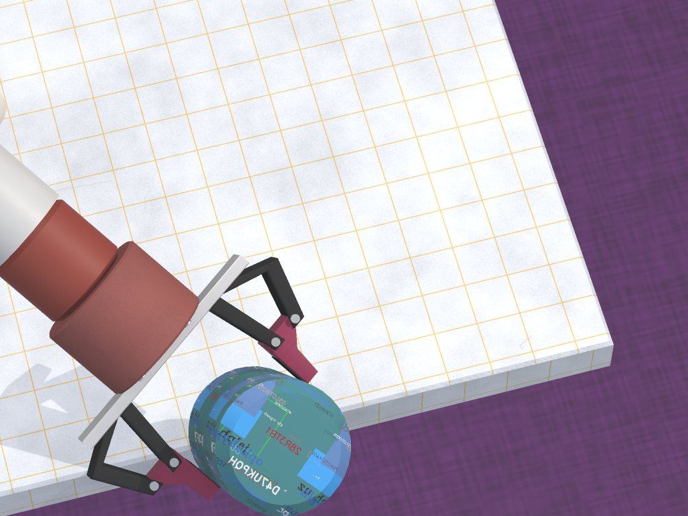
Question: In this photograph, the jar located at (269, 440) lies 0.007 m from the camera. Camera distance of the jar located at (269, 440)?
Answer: That 0.007 m doesn't fit this picture. I'd estimate 1.53 m.

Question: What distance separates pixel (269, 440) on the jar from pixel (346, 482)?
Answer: 0.9 m

